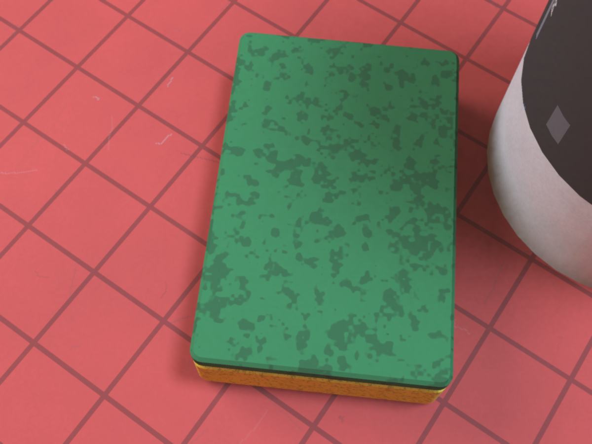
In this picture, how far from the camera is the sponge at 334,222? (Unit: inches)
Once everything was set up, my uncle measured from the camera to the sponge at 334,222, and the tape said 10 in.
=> 10
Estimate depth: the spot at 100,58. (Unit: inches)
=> 12.3
